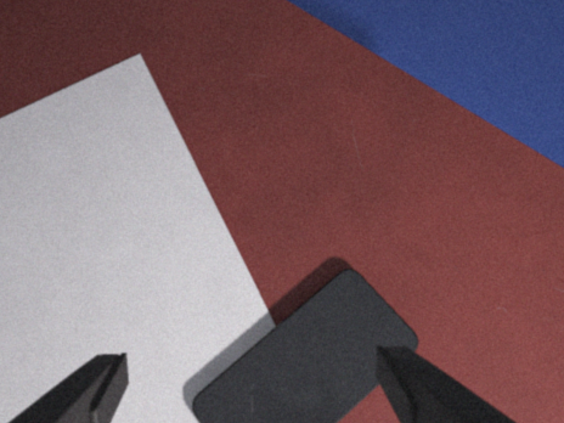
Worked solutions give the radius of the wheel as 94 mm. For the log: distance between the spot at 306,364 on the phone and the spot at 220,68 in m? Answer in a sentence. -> The vector from the spot at 306,364 on the phone to the spot at 220,68 has a length of 0.268 meters.
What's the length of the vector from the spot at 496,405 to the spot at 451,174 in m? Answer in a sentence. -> The vector from the spot at 496,405 to the spot at 451,174 has a length of 0.17 meters.
